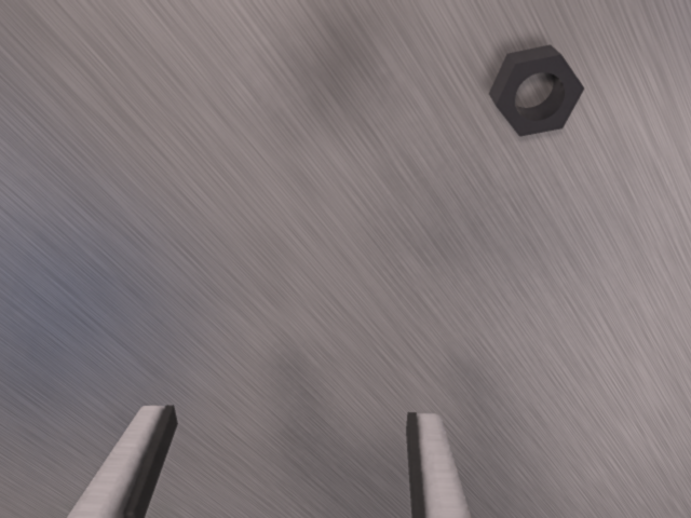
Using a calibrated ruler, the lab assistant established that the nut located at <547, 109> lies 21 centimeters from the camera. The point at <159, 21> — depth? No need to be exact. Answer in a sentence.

The depth is 21 centimeters.

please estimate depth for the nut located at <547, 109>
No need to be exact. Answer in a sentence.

The answer is 21 centimeters.

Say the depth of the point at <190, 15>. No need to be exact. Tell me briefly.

20 centimeters from the camera.

